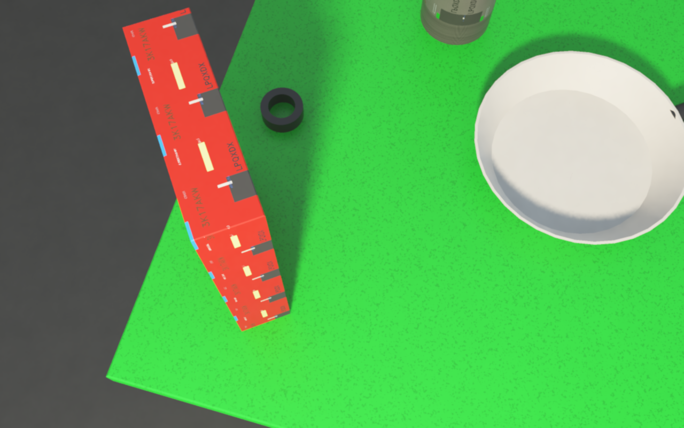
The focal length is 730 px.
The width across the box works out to 54 mm.
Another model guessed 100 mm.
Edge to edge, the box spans 54 mm.
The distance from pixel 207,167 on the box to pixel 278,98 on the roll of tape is 354 mm.
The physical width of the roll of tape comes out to 49 mm.
